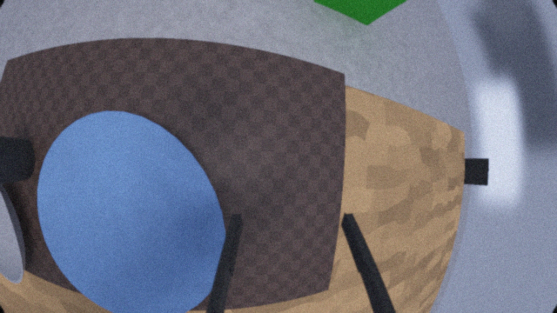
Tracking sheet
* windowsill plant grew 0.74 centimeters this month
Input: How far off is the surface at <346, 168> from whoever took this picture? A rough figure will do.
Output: Approx. 21 centimeters
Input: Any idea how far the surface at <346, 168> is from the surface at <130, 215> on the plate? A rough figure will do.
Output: Approx. 22 centimeters
